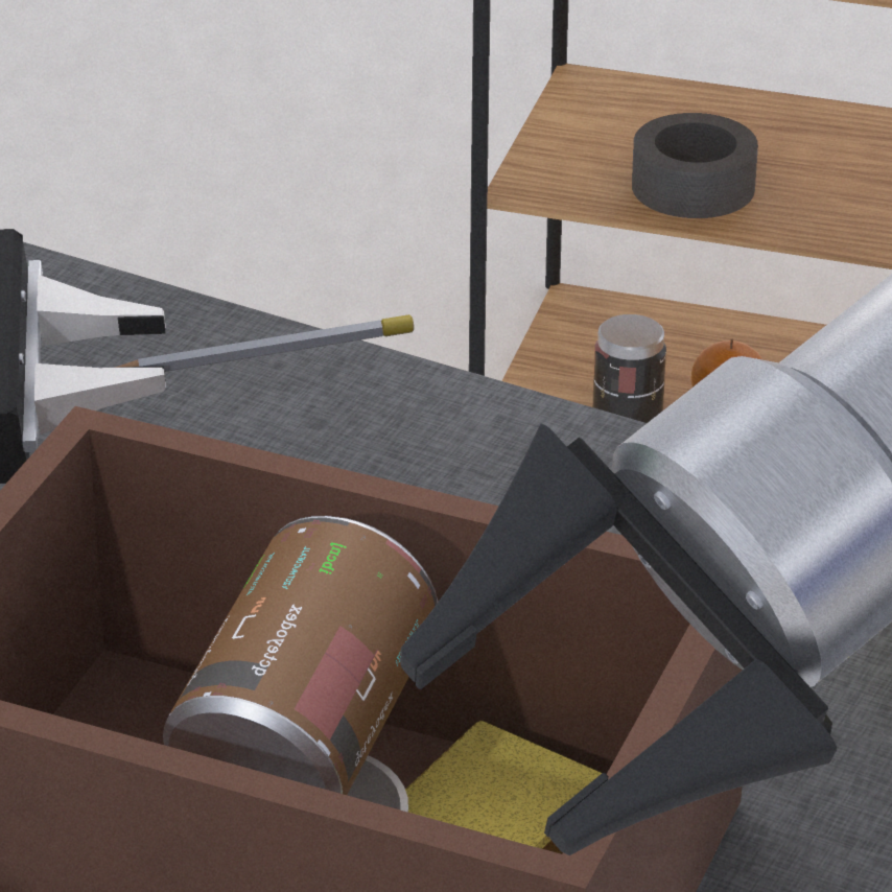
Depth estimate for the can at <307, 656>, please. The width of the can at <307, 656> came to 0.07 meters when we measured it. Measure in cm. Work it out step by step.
Actual span ≈ 7.0 cm (your figure)
Opposite edges: (228, 615), (395, 702)
Span in the image = √((395 − 228)² + (702 − 615)²) = 188 px
Focal length ≈ 3220 px
Depth = focal length × actual span ÷ span in the image = 3220 × 7.0 ÷ 188 = 119.9 cm
